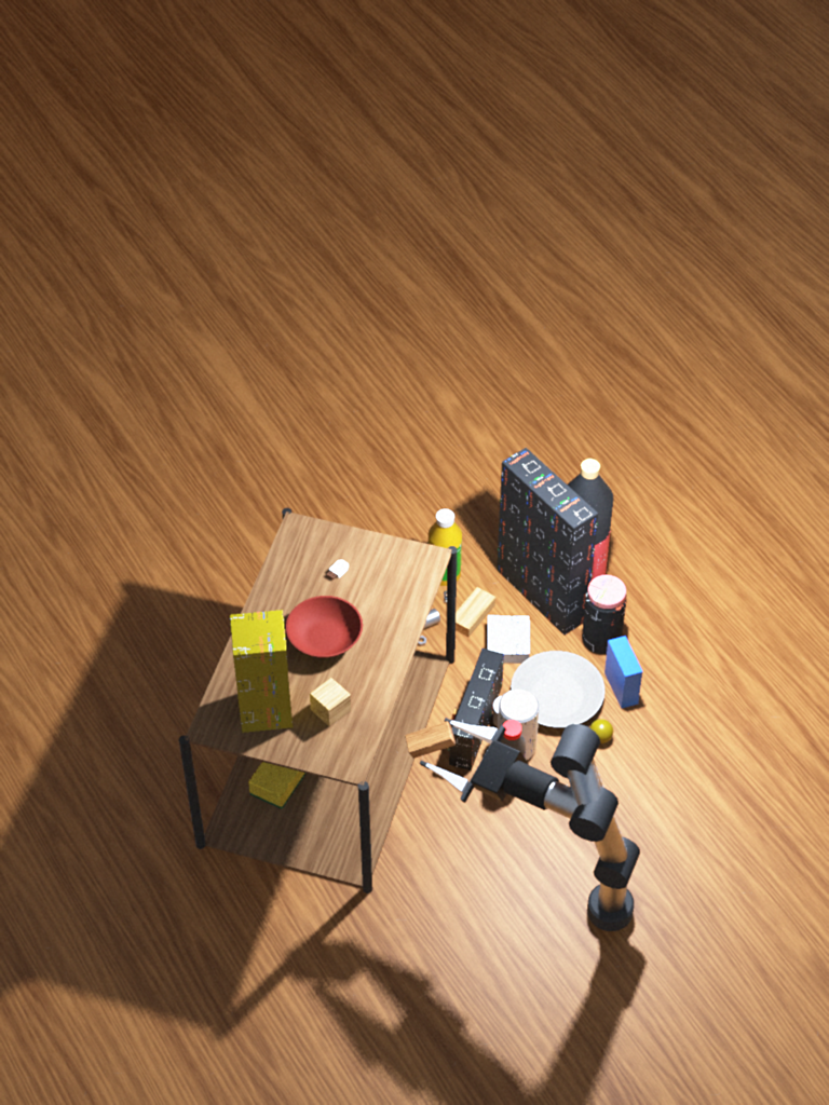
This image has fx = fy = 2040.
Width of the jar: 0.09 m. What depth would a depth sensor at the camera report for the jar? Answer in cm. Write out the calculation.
Real size ≈ 9.0 cm, as given
Endpoints: (584, 611), (624, 617)
Size in the image = sqrt((624 - 584)^2 + (617 - 611)^2) = 40 px
Depth = focal length * real size / size in the image = 2040 * 9.0 / 40 = 459.0 cm
